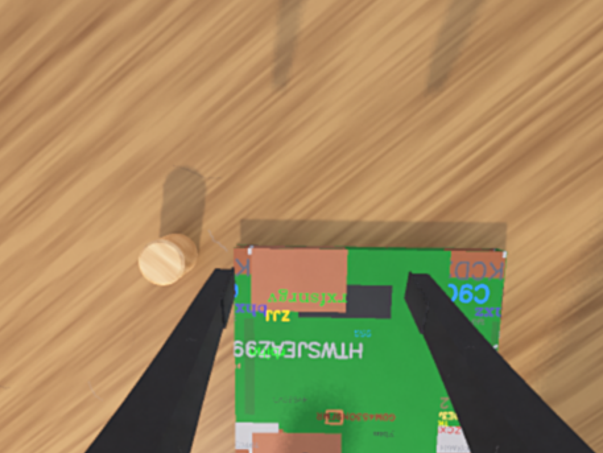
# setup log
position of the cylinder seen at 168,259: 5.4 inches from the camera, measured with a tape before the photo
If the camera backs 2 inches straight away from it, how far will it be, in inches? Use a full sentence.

Going by the figure you gave, it's 7.4 inches.

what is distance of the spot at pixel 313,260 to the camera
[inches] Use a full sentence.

The camera is separated from the spot at pixel 313,260 by 5.9 inches.

